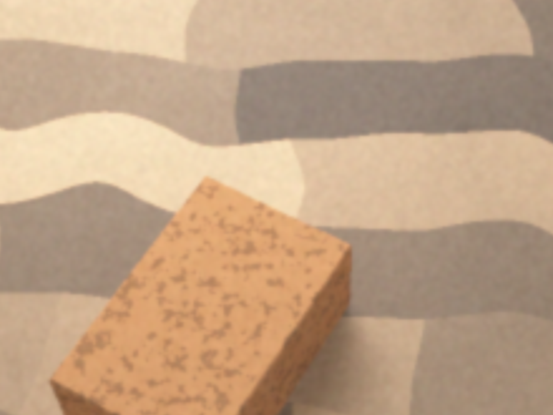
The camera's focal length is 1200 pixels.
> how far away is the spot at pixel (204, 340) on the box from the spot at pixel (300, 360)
4 centimeters.
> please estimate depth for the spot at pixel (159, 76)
52 centimeters.
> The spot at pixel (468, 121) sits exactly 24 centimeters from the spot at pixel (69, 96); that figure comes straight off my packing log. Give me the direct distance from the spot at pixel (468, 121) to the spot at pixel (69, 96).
24 centimeters.
